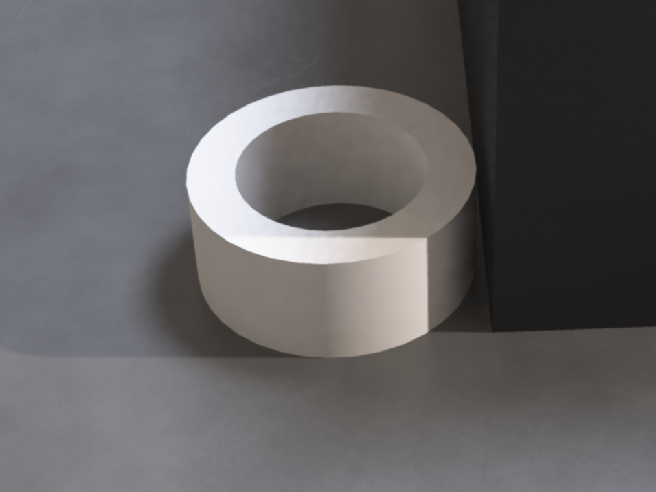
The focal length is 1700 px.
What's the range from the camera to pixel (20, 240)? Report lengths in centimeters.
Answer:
71.9
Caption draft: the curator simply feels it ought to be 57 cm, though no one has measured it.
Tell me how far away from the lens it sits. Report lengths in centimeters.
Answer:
71.9
